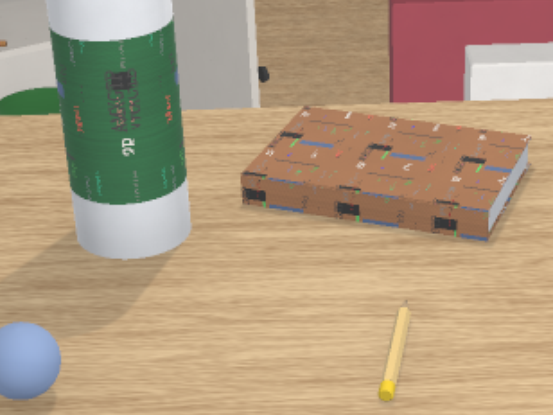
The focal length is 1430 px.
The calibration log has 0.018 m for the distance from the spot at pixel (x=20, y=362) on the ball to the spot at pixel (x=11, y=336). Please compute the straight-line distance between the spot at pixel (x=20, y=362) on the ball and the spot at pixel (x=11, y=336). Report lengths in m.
0.018 m
